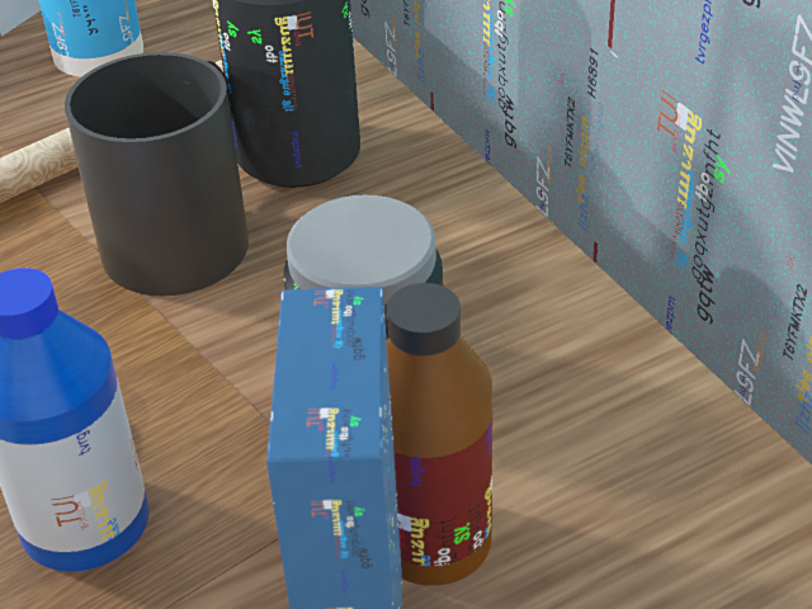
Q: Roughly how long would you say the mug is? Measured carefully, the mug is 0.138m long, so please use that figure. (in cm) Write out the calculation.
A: Actual size = 13.8 cm (as stated)
So the length is 13.8 cm.
